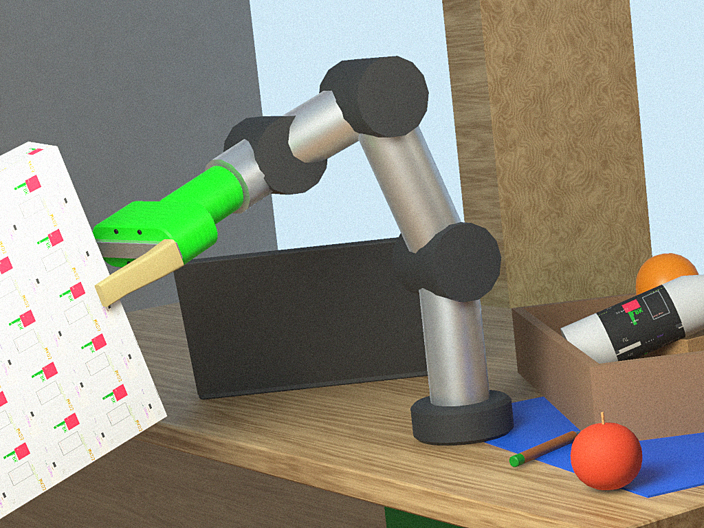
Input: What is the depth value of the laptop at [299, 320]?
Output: 6.9 feet
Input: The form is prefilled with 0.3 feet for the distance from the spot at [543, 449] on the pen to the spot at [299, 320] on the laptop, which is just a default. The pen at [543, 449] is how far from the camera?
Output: 5.6 feet
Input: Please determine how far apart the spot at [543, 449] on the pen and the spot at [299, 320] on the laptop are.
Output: 1.6 feet
